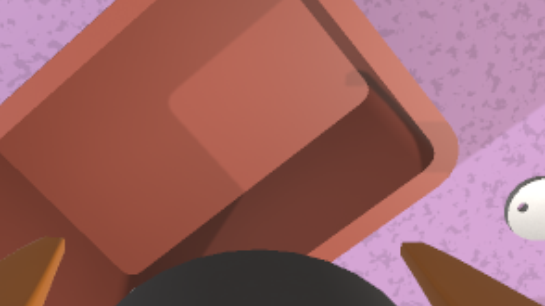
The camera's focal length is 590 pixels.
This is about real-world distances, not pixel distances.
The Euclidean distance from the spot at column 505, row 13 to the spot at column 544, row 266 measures 105 mm.
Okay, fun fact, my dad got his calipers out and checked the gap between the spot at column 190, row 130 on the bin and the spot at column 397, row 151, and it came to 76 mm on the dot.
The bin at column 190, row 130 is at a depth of 215 mm.
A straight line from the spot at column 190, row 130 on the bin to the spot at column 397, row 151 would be 76 mm long.
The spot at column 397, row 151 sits 178 mm from the camera.
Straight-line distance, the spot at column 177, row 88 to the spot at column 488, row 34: 111 mm.
